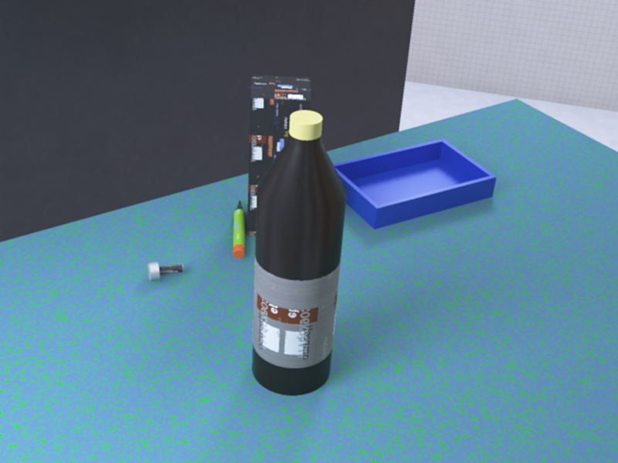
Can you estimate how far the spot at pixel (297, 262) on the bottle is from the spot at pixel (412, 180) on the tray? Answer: Approx. 53.8cm
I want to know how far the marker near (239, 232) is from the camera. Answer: Approx. 118.1cm
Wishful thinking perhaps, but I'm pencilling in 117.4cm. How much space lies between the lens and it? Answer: Approx. 118.1cm
